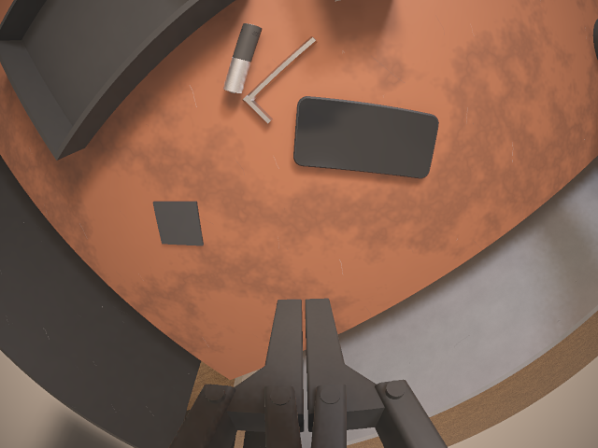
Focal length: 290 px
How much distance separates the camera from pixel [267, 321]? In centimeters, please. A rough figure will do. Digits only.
39
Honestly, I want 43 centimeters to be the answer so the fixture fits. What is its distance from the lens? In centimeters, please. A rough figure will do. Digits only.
39
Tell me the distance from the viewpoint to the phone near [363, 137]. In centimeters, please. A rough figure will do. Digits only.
26
